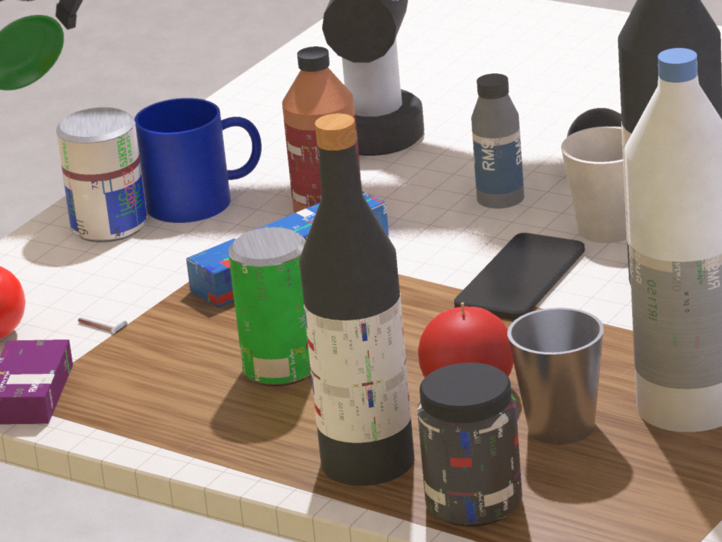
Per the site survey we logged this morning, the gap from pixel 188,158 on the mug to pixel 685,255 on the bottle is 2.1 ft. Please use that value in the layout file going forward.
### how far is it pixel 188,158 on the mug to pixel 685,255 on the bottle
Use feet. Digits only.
2.1

